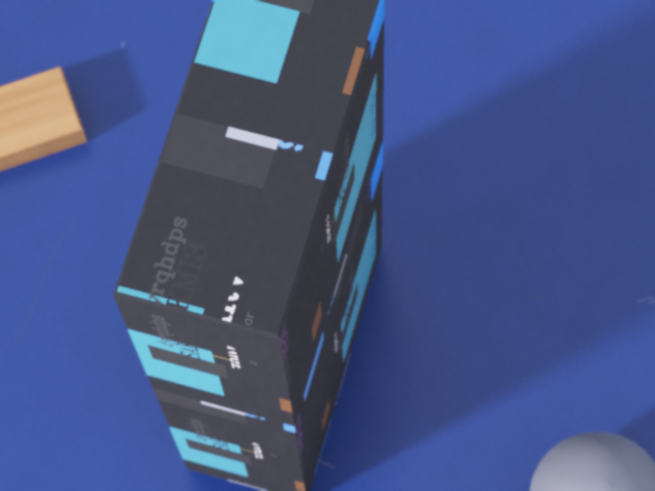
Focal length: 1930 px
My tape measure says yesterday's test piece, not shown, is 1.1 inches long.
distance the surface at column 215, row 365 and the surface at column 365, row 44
3.3 inches
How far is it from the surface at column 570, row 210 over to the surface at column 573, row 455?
3.7 inches
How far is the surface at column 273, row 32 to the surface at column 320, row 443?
6.9 inches
